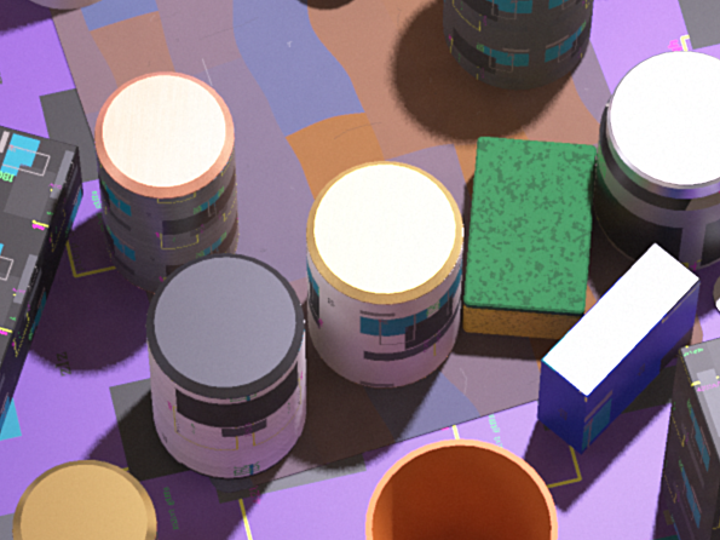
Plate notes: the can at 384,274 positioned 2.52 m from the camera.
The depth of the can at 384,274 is 2.52 m.
